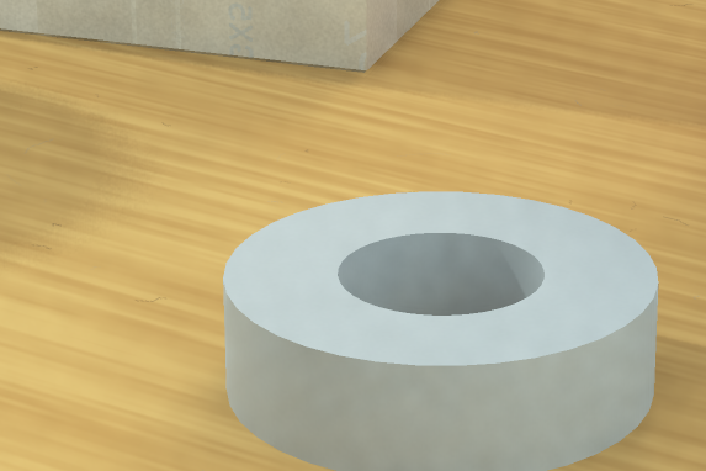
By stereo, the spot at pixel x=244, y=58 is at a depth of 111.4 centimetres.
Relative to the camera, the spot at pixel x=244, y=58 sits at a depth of 111.4 centimetres.
